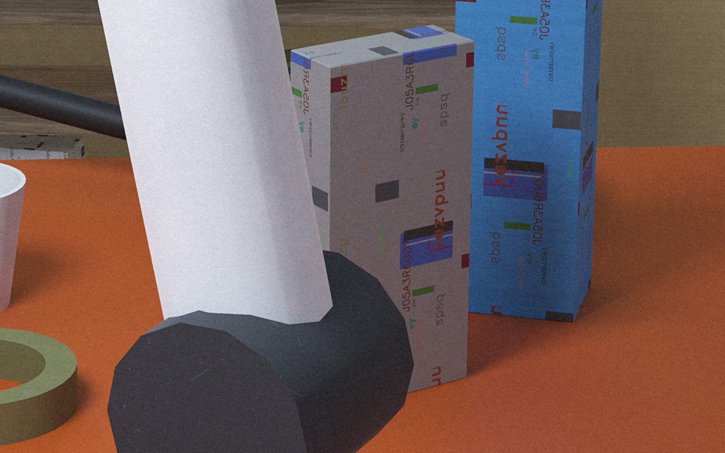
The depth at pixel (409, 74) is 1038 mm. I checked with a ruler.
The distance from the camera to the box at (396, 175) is 1049 mm.
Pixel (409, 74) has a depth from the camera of 1038 mm.
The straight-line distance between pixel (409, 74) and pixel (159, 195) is 297 mm.
